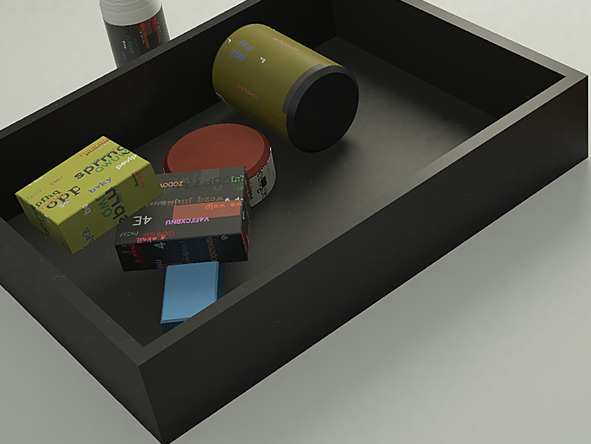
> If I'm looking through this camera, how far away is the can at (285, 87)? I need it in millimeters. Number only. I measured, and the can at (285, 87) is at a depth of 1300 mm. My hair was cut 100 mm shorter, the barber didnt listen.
1300
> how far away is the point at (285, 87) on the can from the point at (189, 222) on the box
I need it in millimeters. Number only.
200
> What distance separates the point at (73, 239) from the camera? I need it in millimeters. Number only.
1154
